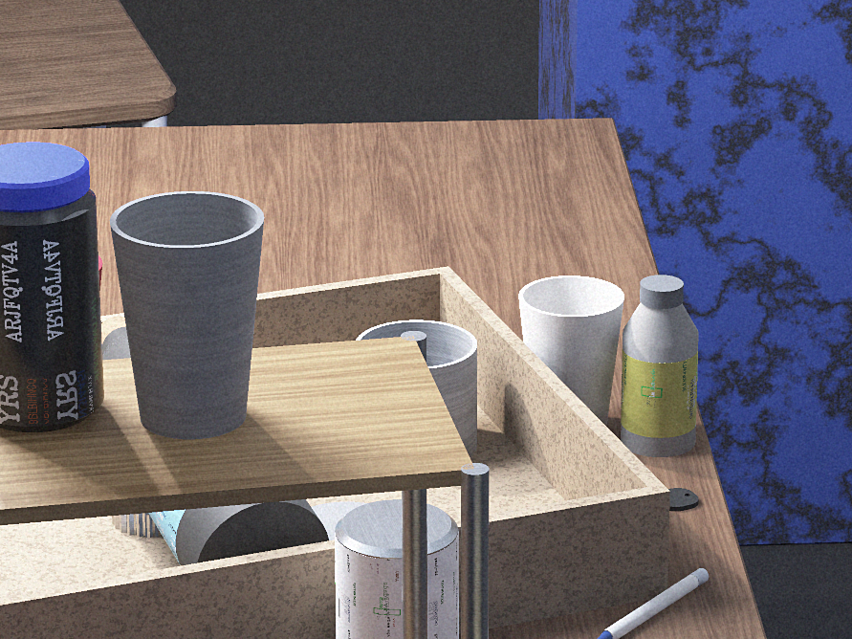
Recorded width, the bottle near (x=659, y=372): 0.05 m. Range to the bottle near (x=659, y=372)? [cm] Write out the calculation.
Actual span = 5.0 cm (your figure)
Edge pixels: (621, 365), (697, 366)
Apparent span = √((697 − 621)² + (366 − 365)²) = 76 px
Focal length ≈ 3540 px
Depth = focal length × actual span ÷ apparent span = 3540 × 5.0 ÷ 76 = 232.9 cm
